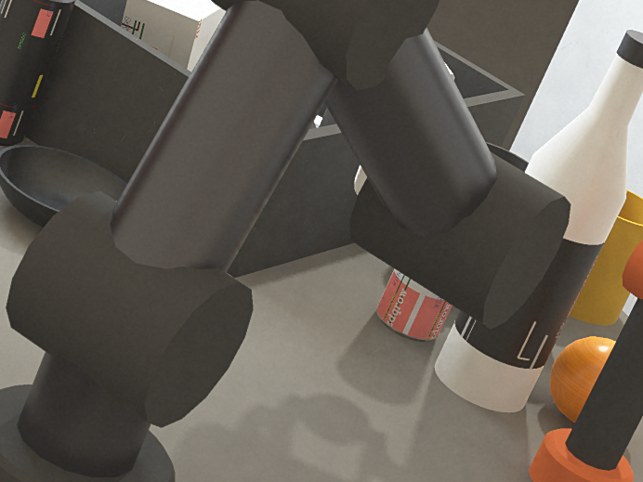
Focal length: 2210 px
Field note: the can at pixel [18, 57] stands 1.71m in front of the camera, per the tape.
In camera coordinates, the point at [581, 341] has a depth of 1.69m.
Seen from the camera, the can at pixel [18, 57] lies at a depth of 1.71m.
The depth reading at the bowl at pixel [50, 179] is 1.7m.
